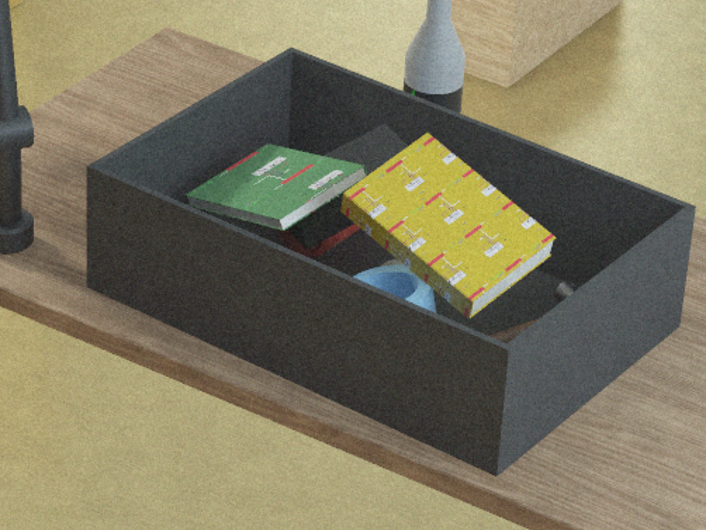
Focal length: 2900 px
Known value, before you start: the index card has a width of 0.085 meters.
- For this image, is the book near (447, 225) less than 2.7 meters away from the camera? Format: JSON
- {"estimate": false}
